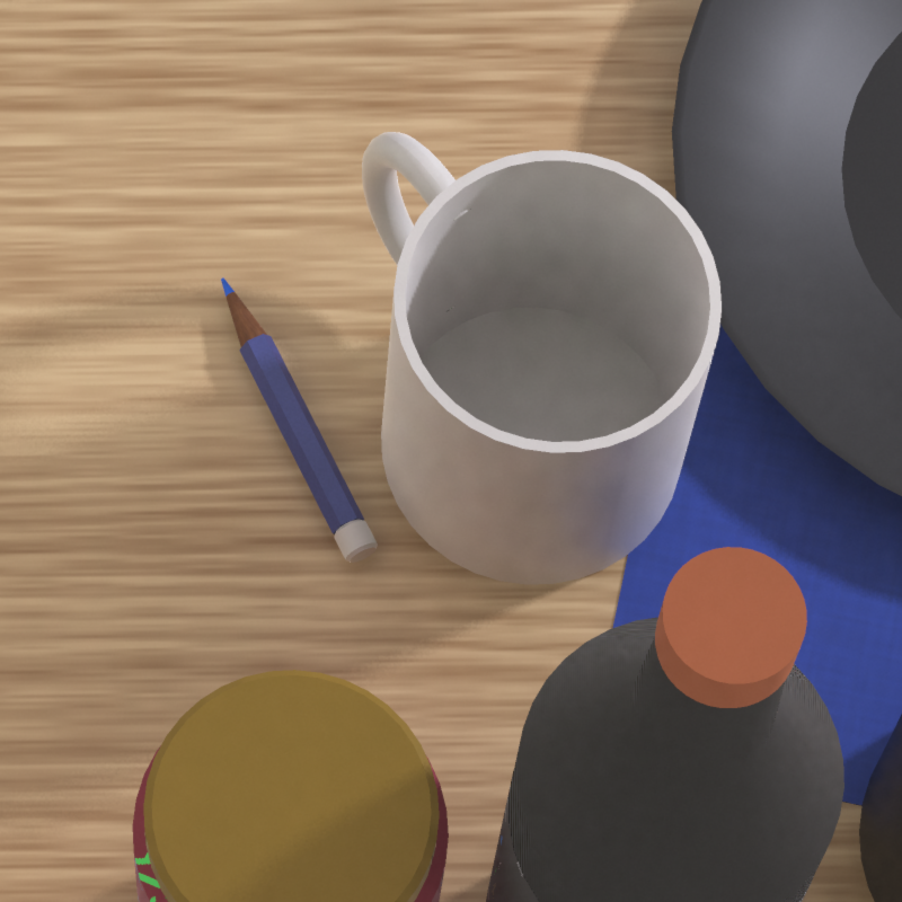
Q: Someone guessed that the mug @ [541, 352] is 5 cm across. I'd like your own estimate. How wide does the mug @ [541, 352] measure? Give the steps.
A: Depth ≈ 112.7 cm
Opposite edges: (388, 363), (716, 339)
Span in the image = √((716 − 388)² + (363 − 339)²) = 329 px
Focal length ≈ 4270 px
Actual span = depth × span in the image ÷ focal length = 112.7 × 329 ÷ 4270 = 8.7 cm
